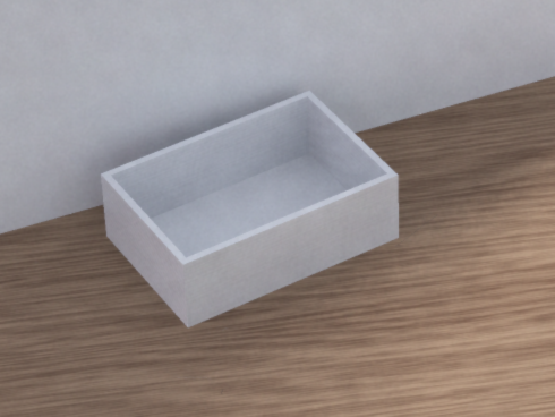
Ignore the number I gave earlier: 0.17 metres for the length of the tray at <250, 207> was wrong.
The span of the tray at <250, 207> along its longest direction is 0.12 metres.
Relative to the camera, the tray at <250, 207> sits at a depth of 1.36 metres.
